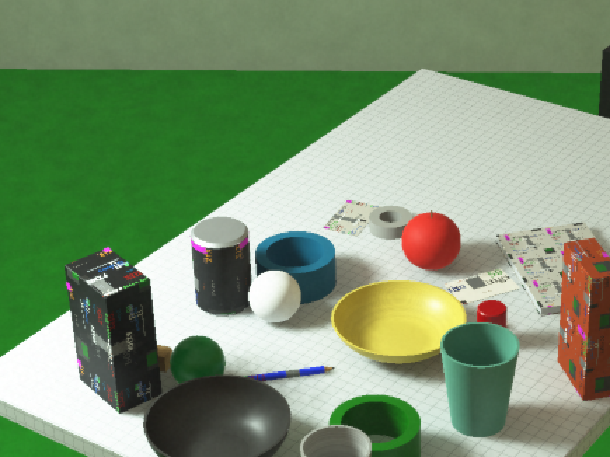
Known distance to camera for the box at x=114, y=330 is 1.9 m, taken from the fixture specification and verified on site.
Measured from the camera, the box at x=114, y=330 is 1.9 m away.
